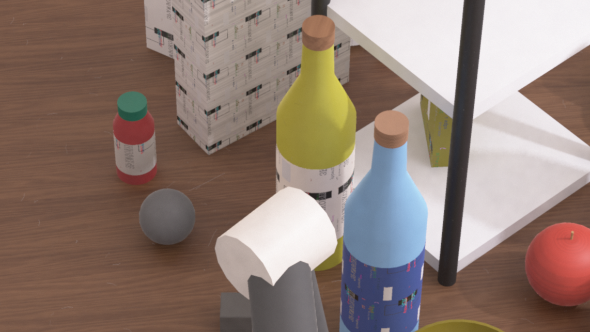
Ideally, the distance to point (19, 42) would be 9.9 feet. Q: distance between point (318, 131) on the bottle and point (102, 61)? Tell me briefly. roughly 1.4 feet
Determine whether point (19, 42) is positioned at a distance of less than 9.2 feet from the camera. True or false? True.
